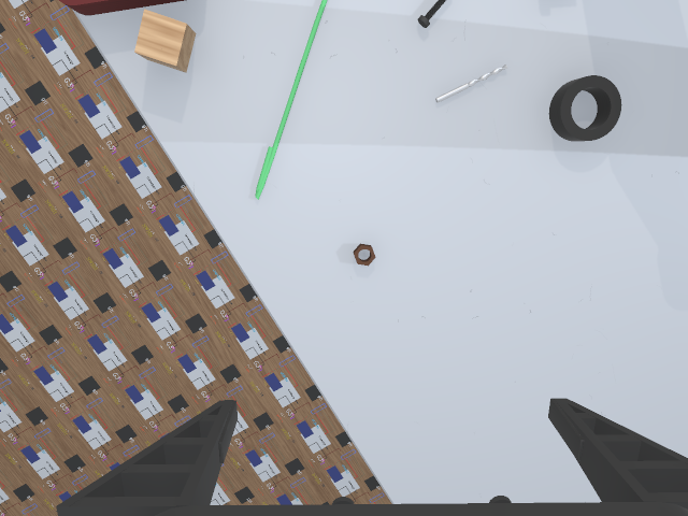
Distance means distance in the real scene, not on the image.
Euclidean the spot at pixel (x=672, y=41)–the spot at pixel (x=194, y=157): 39.4 cm
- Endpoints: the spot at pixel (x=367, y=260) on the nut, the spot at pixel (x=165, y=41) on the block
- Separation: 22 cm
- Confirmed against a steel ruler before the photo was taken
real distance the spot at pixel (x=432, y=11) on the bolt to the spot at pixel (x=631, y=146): 20 cm
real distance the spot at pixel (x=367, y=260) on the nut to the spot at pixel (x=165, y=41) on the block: 22 cm
